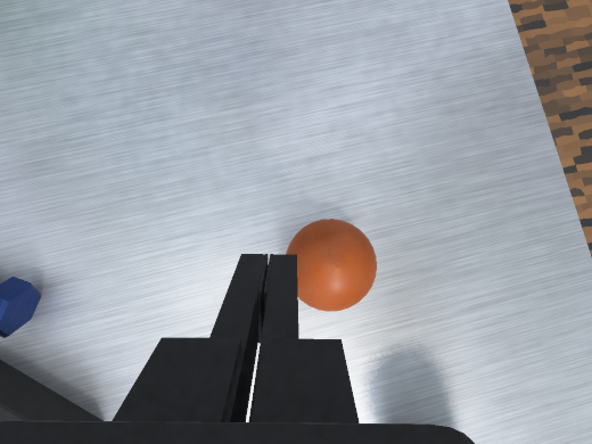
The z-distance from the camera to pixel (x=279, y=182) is 0.243 meters.
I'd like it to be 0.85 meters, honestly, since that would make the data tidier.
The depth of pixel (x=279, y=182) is 0.243 meters.
